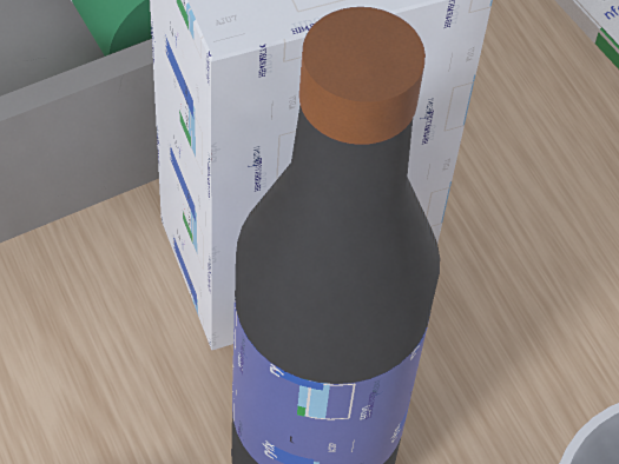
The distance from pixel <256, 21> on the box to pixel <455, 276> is 195 mm.
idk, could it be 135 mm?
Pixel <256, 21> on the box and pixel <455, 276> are 195 mm apart.
